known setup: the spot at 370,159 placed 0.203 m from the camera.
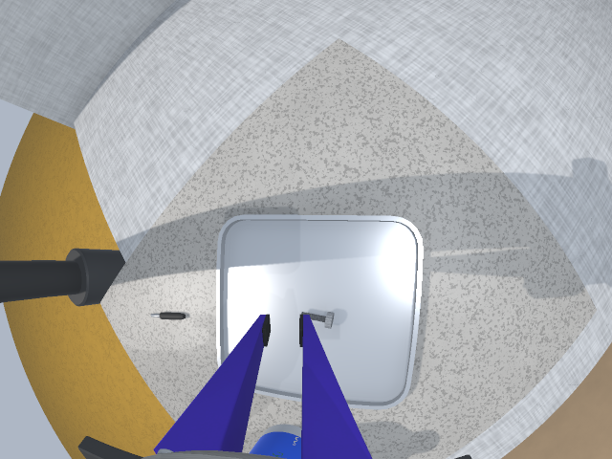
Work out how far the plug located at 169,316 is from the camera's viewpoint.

~0.228 m.

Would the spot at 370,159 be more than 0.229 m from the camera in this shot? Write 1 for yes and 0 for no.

0

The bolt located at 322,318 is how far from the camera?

~0.191 m.

